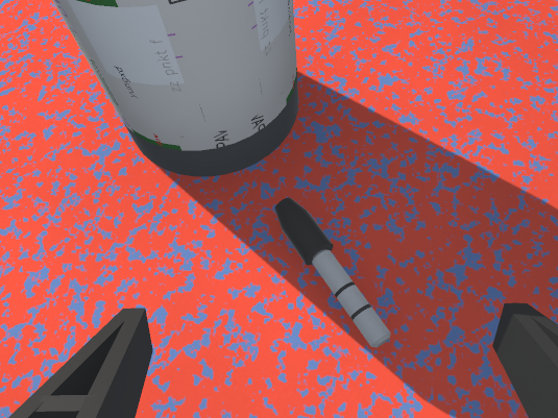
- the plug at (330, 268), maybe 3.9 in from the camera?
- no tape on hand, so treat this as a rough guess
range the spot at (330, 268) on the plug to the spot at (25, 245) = 3.9 in
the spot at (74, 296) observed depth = 5.5 in
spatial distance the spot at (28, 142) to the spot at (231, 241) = 3.5 in
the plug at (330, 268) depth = 5 in
